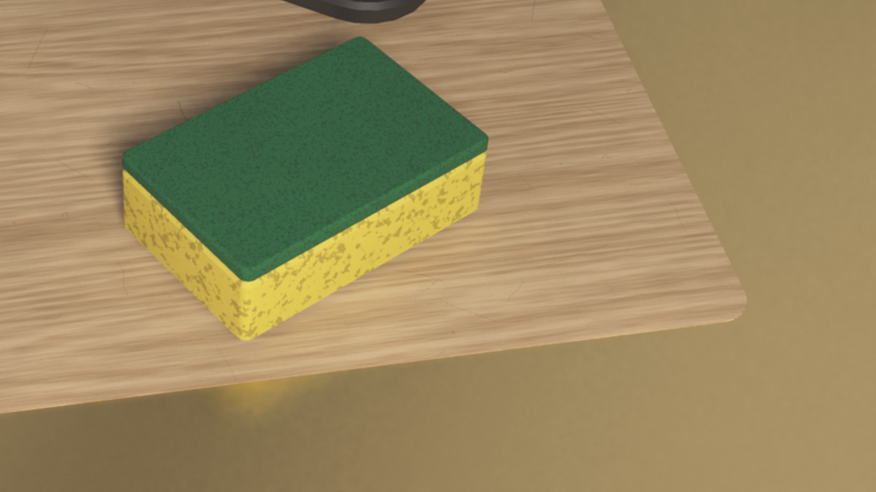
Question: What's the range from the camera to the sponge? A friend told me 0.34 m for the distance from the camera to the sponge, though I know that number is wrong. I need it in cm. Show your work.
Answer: True size: about 10.6 cm
Edge pixels: (160, 261), (442, 99)
Apparent size = sqrt((442 - 160)^2 + (261 - 99)^2) = 325 px
Focal length: about 1920 px
Depth = focal length * true size / apparent size = 1920 * 10.6 / 325 = 62.6 cm
